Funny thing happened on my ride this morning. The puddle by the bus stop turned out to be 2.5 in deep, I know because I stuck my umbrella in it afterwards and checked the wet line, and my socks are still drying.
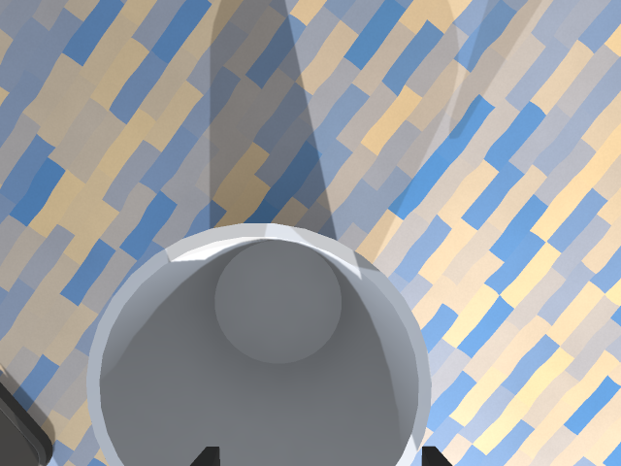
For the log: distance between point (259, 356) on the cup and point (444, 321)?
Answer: roughly 3 in
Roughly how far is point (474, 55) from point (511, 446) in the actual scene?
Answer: roughly 6.3 in
